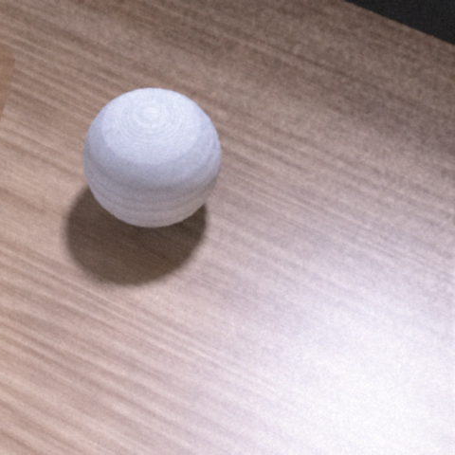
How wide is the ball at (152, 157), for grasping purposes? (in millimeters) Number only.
55
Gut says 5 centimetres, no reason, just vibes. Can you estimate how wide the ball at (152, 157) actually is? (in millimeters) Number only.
55
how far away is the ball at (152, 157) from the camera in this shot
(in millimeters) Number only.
622
